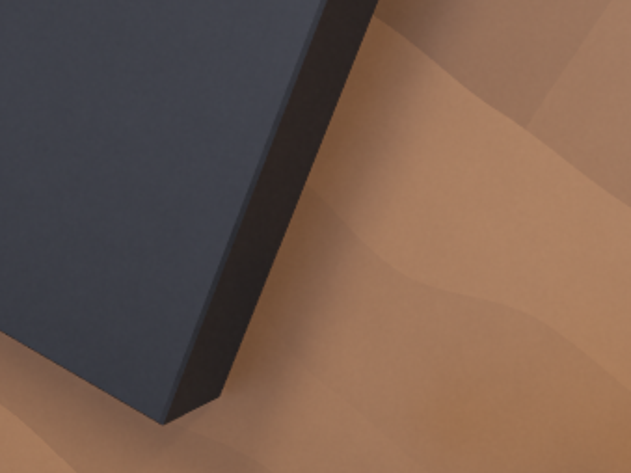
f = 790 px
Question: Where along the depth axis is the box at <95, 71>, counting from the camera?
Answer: 0.164m

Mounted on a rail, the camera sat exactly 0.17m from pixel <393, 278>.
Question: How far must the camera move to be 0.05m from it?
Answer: 0.12m

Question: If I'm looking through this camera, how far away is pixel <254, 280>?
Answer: 0.174m

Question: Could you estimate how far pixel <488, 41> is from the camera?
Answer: 0.159m

